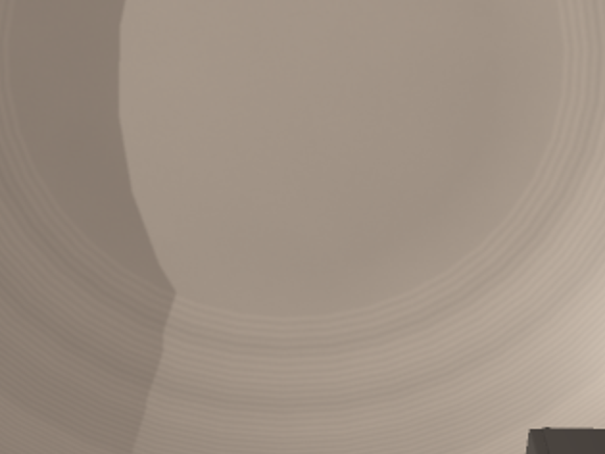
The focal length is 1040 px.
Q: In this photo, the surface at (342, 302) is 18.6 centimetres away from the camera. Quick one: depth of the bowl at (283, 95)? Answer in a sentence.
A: The camera is 16.6 centimetres from the bowl at (283, 95).
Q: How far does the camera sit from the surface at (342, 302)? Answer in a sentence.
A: No need to estimate: it's 18.6 centimetres.
